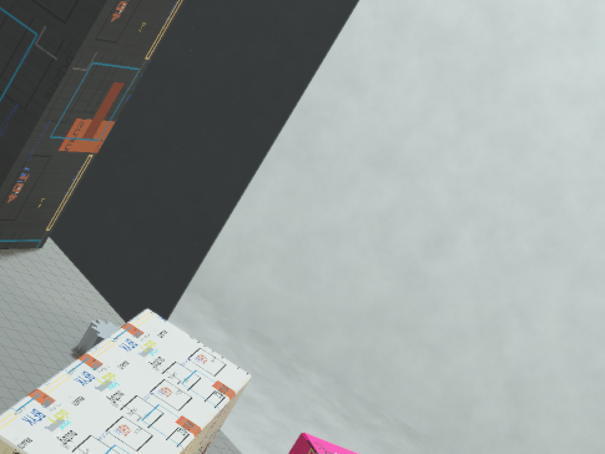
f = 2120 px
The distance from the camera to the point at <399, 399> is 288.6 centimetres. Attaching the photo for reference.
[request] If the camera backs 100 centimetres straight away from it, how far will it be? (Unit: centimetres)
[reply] 388.6 centimetres.
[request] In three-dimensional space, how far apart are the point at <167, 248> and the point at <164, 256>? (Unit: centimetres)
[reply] 0.8 centimetres.
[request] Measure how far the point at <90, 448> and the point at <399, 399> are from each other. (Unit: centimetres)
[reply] 233.3 centimetres.
